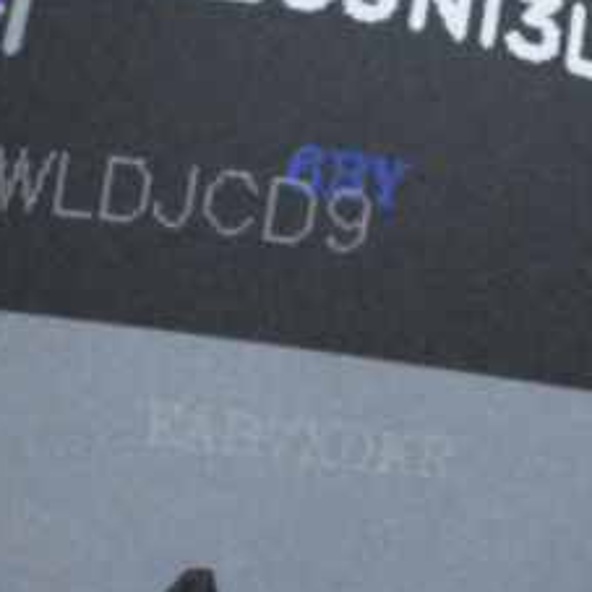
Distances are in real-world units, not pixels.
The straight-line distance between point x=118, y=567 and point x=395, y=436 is 51 millimeters.
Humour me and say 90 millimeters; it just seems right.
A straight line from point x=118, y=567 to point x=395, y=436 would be 51 millimeters long.
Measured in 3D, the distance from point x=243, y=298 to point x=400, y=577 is 54 millimeters.
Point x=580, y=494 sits 113 millimeters from the camera.
